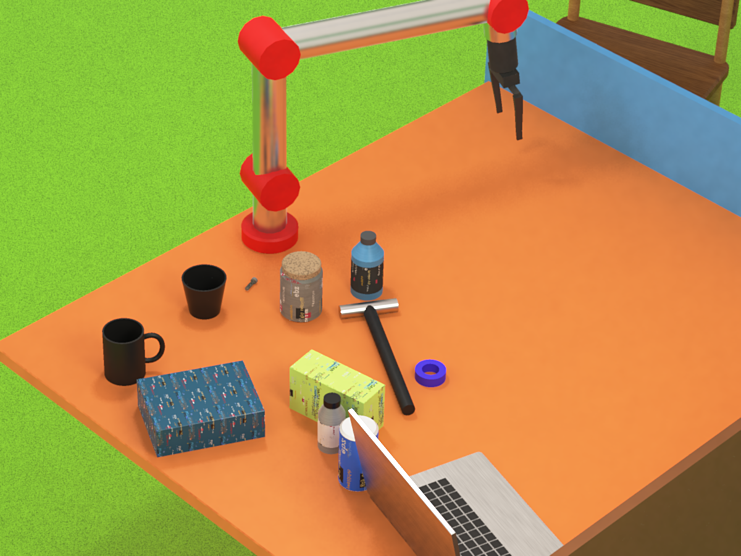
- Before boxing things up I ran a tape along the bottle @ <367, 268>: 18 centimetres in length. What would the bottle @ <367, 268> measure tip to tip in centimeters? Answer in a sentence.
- The true length of the bottle @ <367, 268>, not its pixel size, is 18 centimetres.
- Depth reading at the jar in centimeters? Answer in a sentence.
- The camera is separated from the jar by 542 centimetres.
